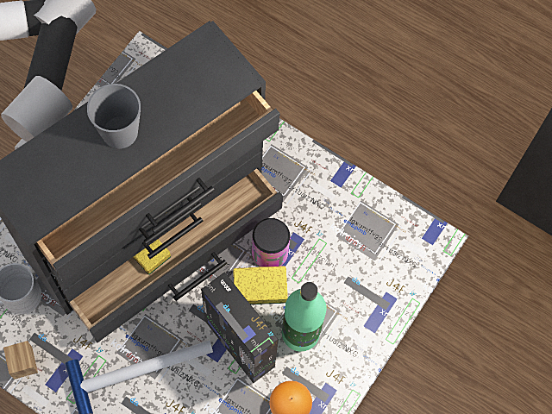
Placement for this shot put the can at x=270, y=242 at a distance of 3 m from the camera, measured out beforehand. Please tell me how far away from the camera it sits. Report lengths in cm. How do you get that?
Distance from the camera: about 300.0 cm, as given
Answer: 300.0 cm
